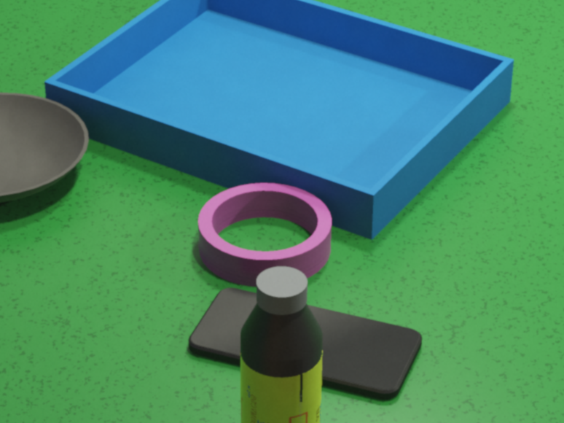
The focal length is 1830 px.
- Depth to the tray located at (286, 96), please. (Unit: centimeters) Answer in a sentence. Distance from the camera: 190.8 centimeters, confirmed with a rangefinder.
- It's 190.8 centimeters.
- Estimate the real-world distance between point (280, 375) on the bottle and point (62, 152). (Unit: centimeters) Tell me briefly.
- 50 centimeters
